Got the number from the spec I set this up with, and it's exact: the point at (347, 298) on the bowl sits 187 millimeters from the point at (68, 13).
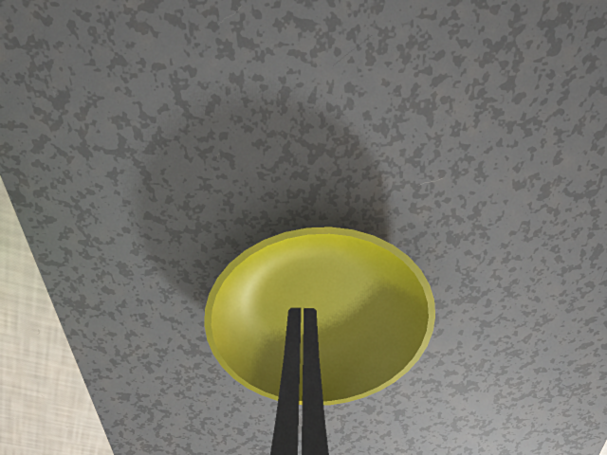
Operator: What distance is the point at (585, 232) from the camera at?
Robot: 219 millimeters
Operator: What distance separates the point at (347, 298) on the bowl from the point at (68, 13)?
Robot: 187 millimeters
